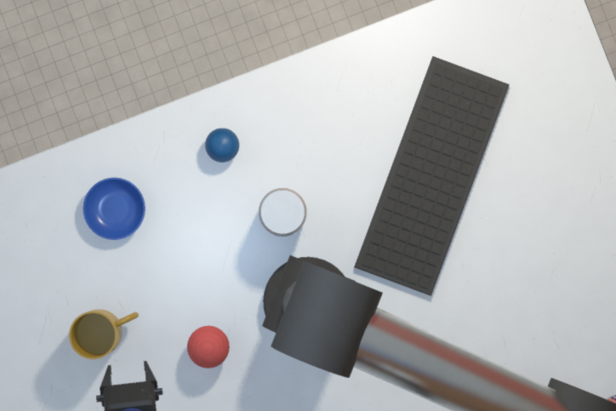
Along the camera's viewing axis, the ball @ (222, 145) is 8.4 ft out.
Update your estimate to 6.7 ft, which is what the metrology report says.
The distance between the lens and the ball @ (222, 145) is 6.7 ft.
